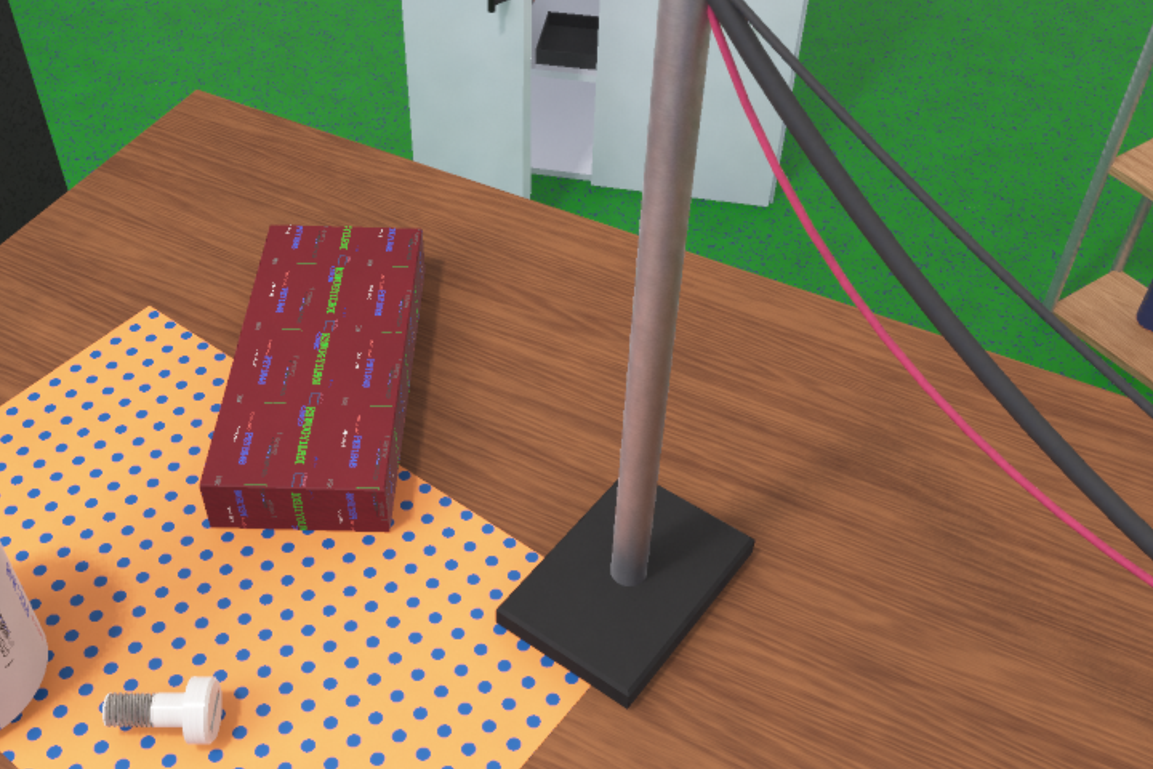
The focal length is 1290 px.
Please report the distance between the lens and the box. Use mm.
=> 713 mm
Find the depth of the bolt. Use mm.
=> 588 mm
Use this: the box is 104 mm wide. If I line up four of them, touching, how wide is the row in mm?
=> 416 mm
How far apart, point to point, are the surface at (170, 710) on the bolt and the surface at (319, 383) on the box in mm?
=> 208 mm
